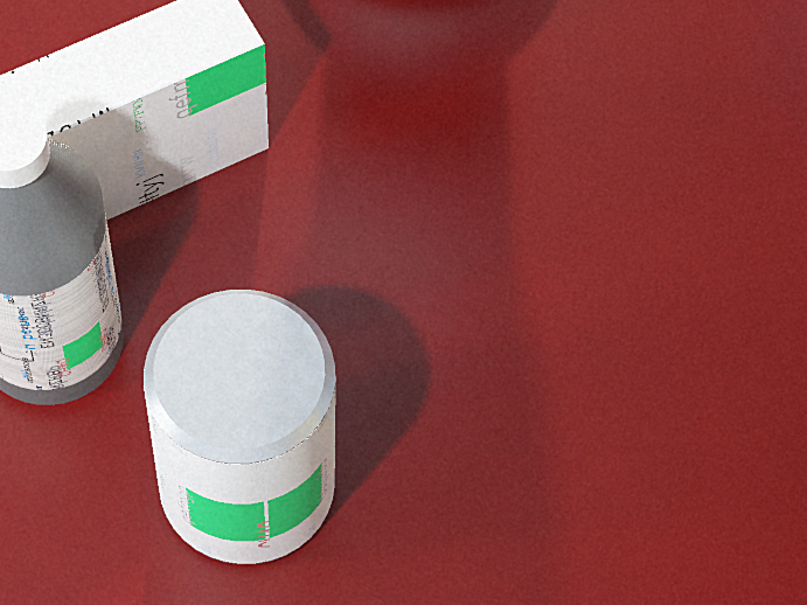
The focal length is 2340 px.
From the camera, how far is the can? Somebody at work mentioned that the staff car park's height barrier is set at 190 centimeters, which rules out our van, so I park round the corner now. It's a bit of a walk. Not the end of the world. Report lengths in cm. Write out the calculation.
True span ≈ 7.1 cm
Opposite edges: (150, 426), (334, 426)
Span in pixels = 334 − 150 = 184 px
Depth = focal length × true span ÷ span in pixels = 2340 × 7.1 ÷ 184 = 90.3 cm
